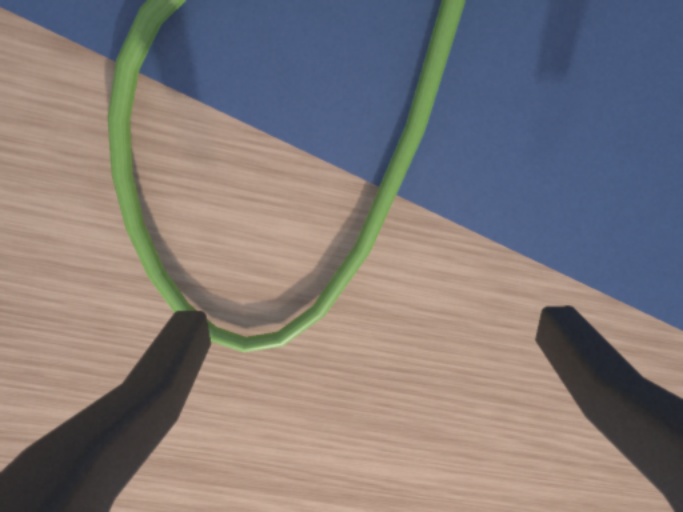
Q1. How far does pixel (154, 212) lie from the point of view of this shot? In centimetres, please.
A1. about 13.8 cm

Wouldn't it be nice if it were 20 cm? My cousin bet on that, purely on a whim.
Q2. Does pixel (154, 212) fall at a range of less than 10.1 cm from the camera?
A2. no

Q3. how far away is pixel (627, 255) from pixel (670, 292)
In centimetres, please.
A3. about 2.5 cm

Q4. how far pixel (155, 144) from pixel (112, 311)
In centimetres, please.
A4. about 6.5 cm

